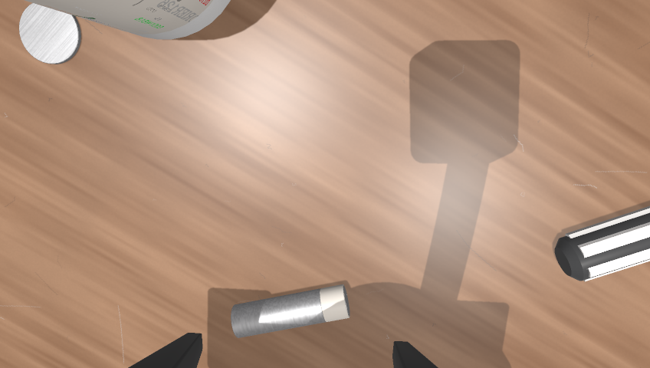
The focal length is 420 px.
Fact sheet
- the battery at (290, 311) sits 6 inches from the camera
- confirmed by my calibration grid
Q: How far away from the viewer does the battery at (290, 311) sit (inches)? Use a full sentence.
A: The z-distance from the camera to the battery at (290, 311) is 6 inches.
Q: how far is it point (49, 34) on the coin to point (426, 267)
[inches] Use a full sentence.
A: Measured in 3D, the distance from point (49, 34) on the coin to point (426, 267) is 6 inches.
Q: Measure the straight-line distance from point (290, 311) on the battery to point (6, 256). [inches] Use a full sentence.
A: Taking depth into account, point (290, 311) on the battery and point (6, 256) are 5 inches apart.
